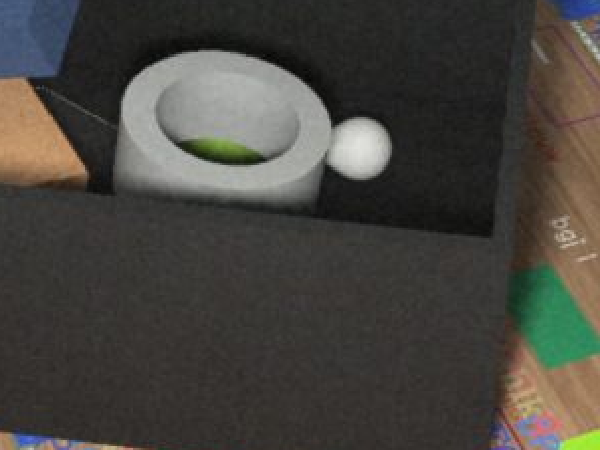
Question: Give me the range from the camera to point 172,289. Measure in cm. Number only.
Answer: 84.6

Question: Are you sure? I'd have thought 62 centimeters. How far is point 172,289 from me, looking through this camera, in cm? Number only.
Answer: 84.6

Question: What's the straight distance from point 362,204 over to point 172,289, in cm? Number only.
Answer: 23.4

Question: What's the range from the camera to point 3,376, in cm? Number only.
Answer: 91

